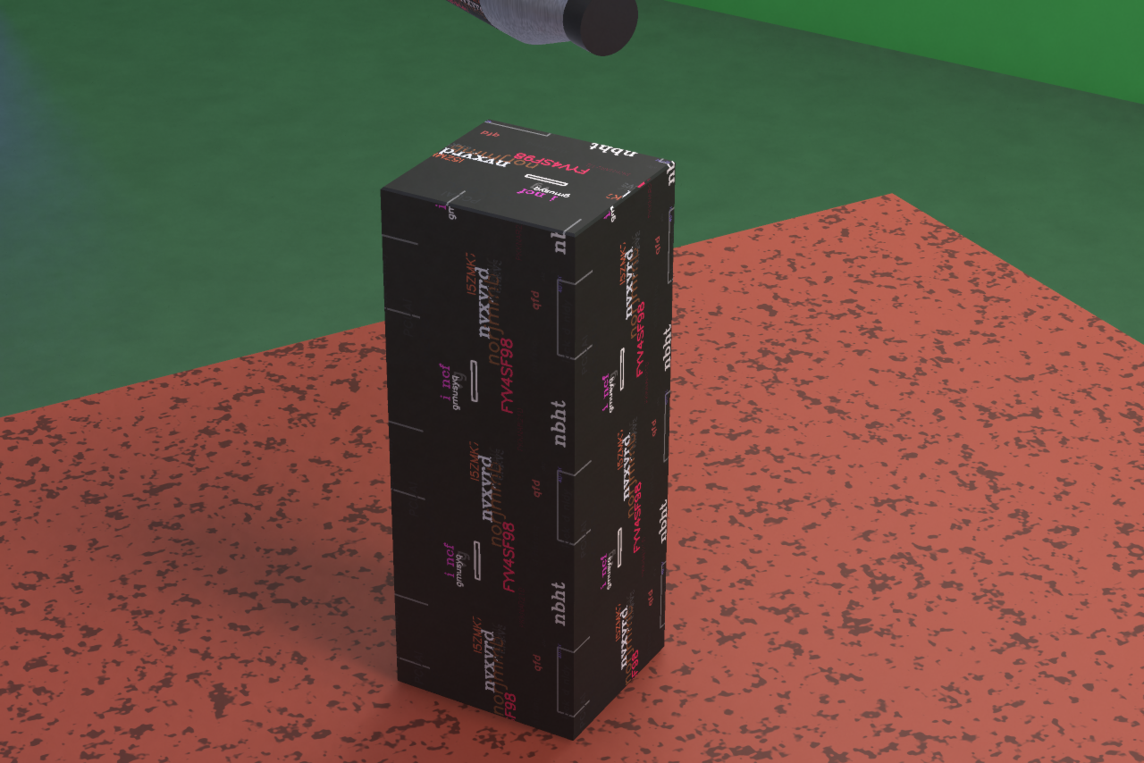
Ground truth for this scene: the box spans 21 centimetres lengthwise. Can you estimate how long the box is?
21 centimetres
